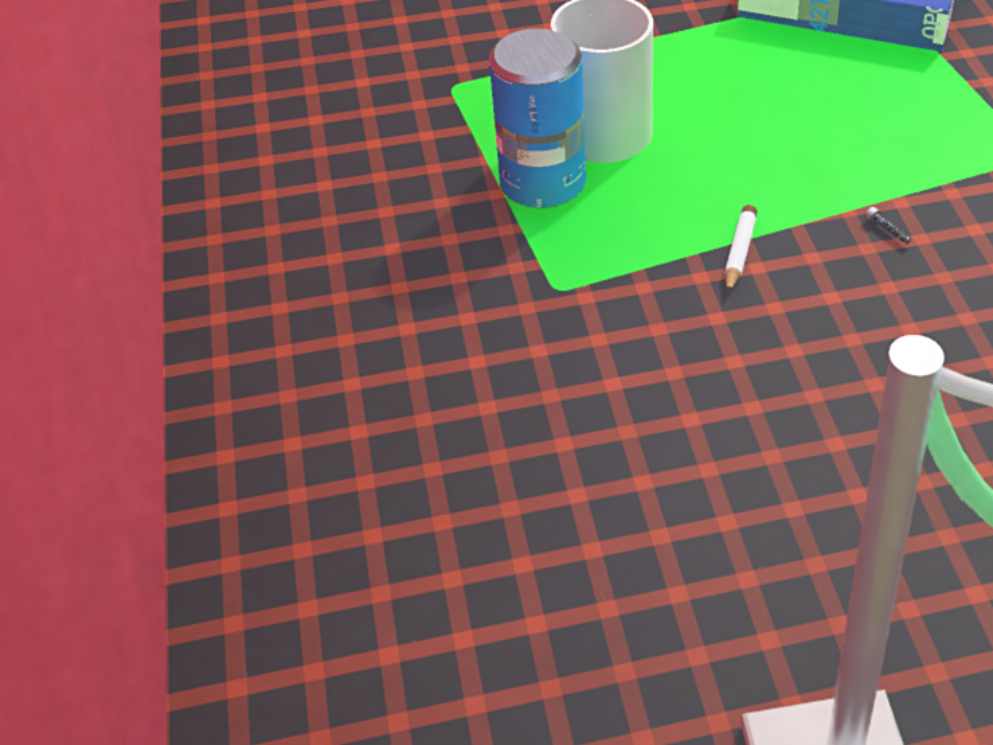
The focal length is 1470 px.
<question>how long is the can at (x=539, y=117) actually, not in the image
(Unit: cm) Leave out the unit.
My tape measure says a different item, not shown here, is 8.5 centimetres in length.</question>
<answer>13.2</answer>
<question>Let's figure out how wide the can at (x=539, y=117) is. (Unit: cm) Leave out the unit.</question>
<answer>6.5</answer>
